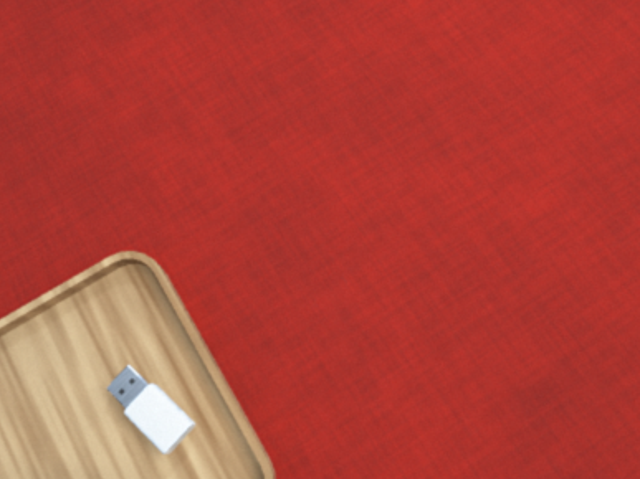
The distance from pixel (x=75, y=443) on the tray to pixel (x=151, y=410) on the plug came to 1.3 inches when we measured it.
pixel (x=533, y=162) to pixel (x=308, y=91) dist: 3.6 inches
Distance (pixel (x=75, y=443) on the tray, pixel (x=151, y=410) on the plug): 1.3 inches
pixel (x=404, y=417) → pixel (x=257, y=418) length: 2 inches
